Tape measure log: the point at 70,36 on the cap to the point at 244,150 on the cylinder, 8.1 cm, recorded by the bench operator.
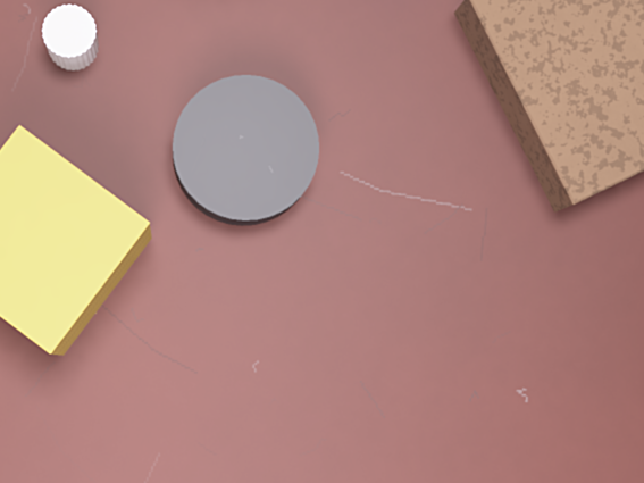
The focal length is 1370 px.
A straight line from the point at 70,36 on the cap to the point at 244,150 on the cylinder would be 8.1 cm long.
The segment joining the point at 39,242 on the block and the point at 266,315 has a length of 10.7 cm.
